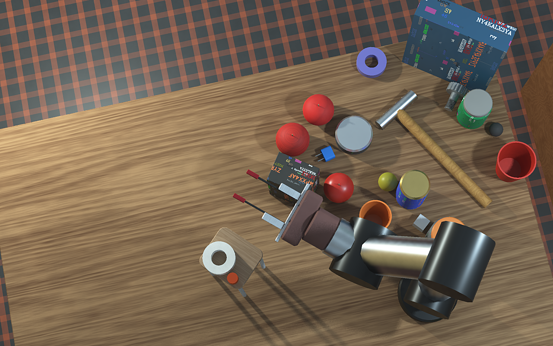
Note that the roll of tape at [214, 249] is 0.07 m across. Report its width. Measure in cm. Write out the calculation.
Physical span ~ 7.0 cm (given)
Answer: 7.0 cm
